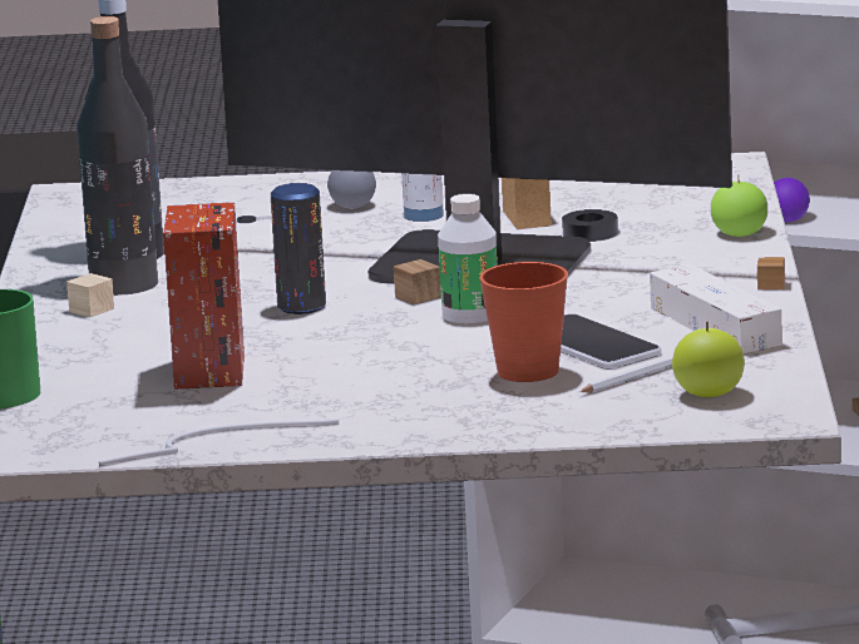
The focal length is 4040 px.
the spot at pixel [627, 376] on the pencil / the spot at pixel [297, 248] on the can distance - 0.43 m
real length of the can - 0.14 m
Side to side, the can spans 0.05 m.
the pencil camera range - 3.92 m
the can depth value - 4.13 m
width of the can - 0.05 m
